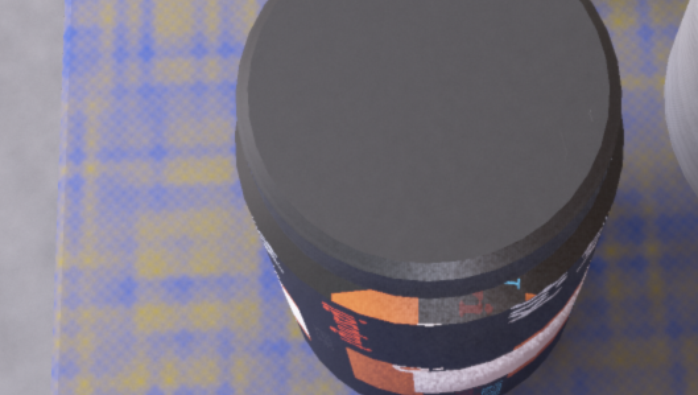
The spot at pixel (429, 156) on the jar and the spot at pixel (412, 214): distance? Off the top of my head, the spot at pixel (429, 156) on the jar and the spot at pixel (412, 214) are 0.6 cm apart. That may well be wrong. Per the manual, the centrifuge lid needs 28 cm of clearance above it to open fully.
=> ~0.9 cm
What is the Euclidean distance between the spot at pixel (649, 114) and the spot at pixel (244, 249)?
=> ~9.4 cm
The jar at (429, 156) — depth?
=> ~21.1 cm
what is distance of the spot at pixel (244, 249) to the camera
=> ~32.5 cm
